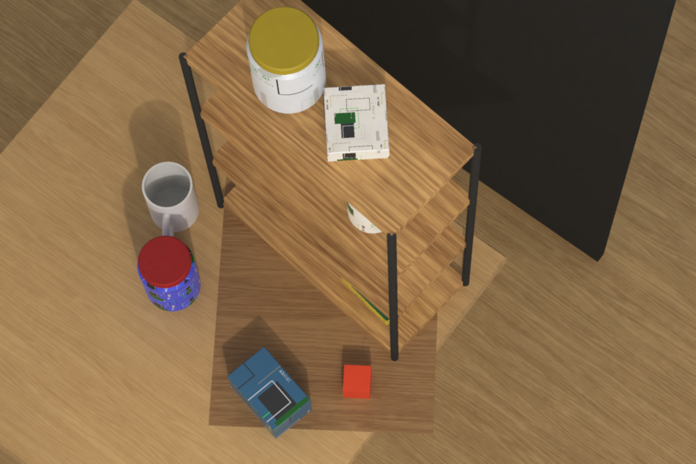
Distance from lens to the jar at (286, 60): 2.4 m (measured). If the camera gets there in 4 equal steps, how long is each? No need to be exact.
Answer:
0.6 m
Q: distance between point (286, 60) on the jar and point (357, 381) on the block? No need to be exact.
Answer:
0.7 m
